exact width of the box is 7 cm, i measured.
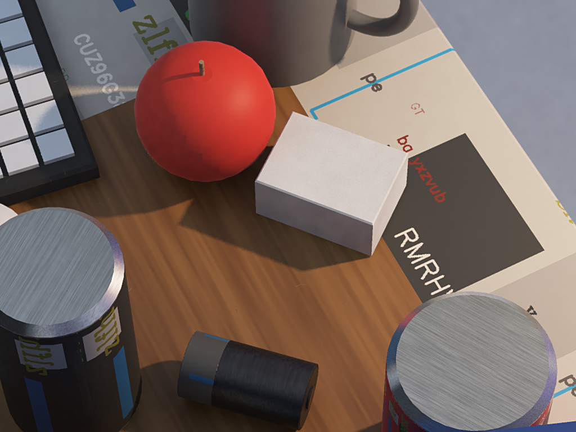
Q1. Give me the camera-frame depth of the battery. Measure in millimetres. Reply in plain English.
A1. The camera is 989 millimeters from the battery.

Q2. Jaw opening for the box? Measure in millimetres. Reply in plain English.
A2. 70 millimeters, as you mentioned.

